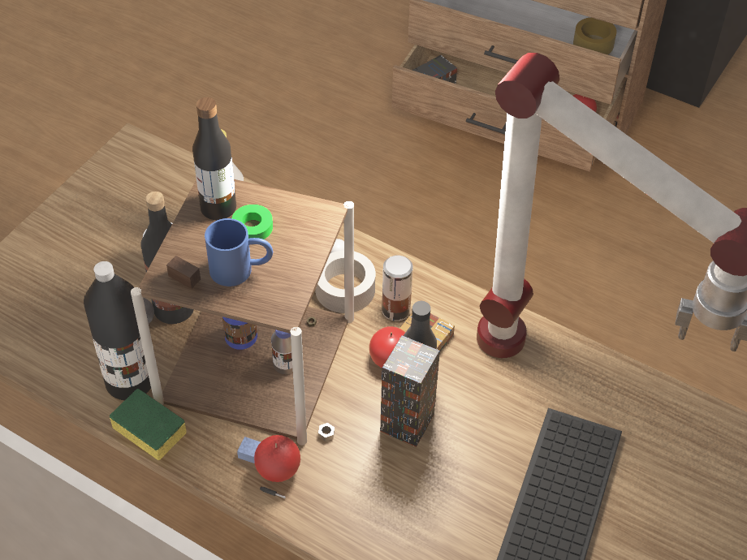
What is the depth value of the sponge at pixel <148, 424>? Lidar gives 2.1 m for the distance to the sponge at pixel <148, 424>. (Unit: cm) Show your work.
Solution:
Distance from the camera = 210.0 cm (from the question)
There's nothing to calculate: the depth is 210.0 cm.
